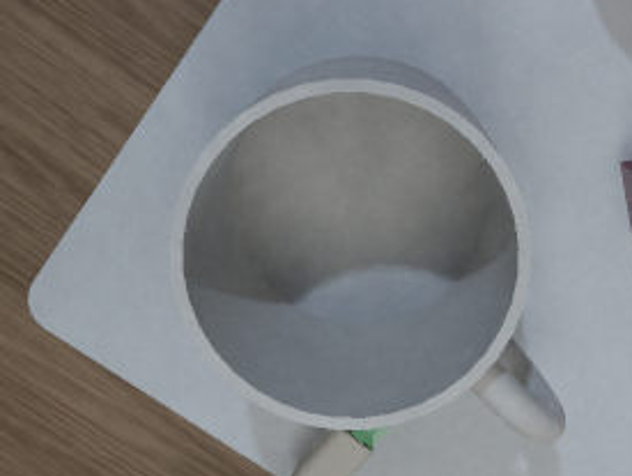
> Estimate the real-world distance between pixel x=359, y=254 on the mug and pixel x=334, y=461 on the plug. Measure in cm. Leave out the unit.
6.3
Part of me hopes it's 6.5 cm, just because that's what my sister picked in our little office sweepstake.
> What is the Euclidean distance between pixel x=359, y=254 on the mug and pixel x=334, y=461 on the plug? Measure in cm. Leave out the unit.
6.3
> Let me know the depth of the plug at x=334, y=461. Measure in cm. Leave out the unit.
33.6
